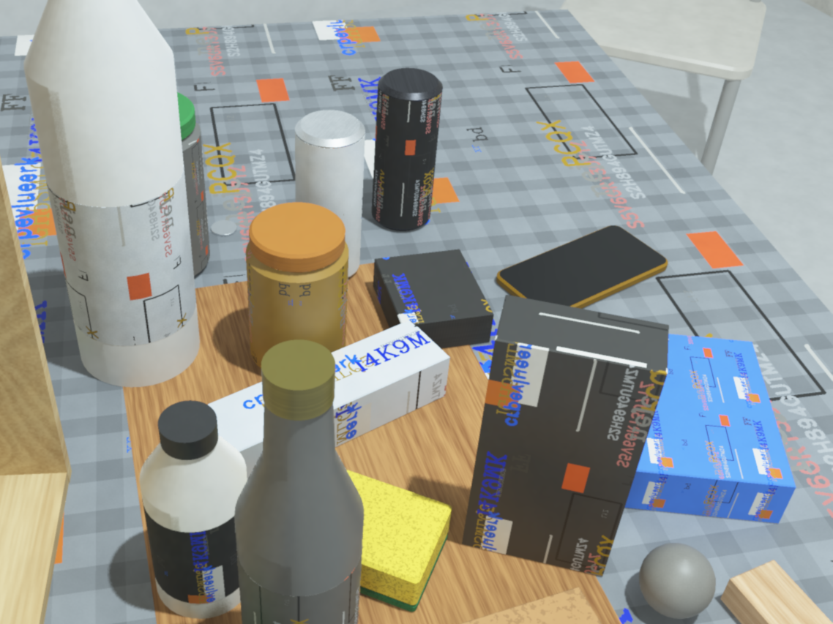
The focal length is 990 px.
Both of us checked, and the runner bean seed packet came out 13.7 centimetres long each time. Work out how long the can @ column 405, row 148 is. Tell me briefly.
Along its longest axis, the can @ column 405, row 148 measures 14 centimetres.

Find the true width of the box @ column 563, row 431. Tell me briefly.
For the box @ column 563, row 431, the width is 8.7 centimetres.

